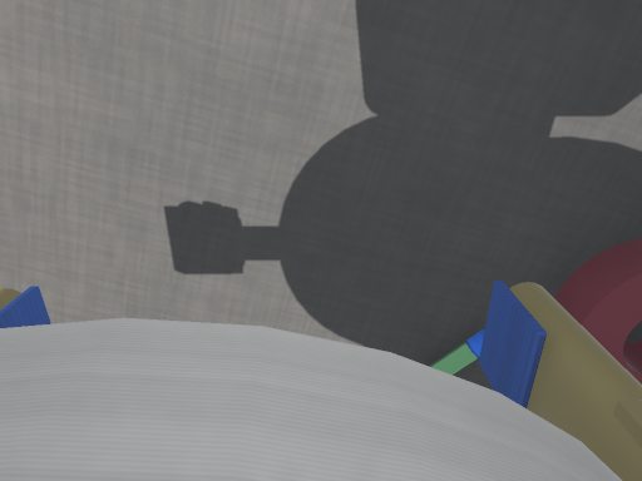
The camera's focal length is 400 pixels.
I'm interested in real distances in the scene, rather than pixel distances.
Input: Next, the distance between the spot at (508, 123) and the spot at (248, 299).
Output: 11.8 cm.
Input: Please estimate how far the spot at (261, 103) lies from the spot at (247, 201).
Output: 3.5 cm.
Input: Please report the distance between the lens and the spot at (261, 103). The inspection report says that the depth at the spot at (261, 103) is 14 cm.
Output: 14 cm.
